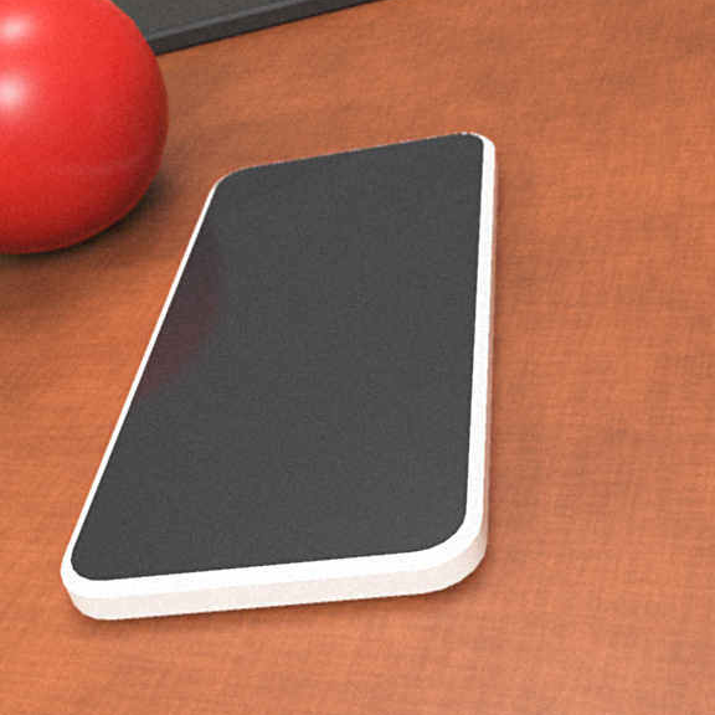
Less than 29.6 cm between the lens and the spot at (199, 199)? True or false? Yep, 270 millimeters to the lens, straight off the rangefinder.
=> True.
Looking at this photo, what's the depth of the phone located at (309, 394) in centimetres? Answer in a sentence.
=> It's 19.3 cm away.
